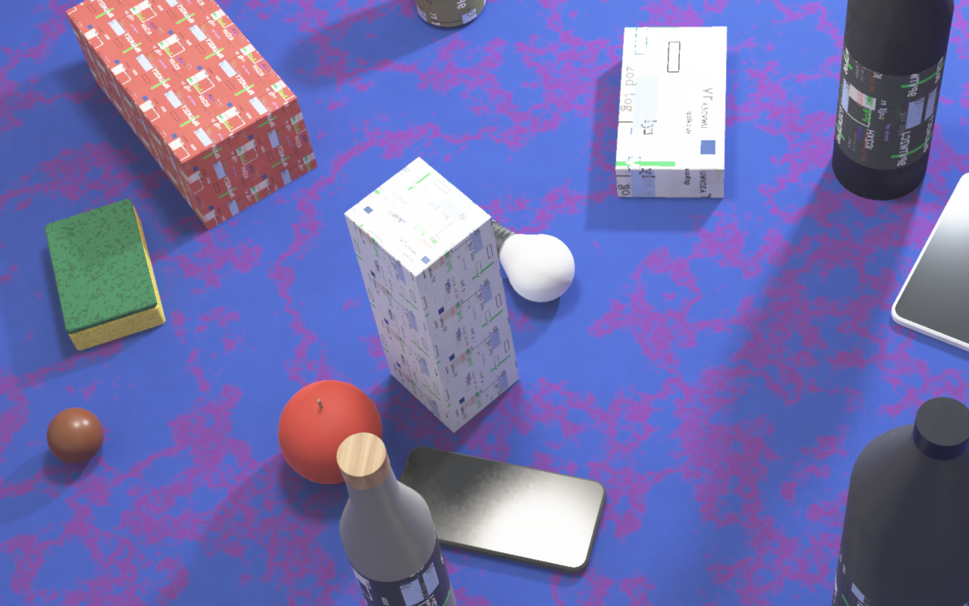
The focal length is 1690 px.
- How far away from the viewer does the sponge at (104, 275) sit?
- 137.1 centimeters
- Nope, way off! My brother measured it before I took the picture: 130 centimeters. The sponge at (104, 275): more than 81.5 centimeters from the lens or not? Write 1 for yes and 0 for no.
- 1
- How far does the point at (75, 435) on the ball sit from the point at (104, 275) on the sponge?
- 14.6 centimeters
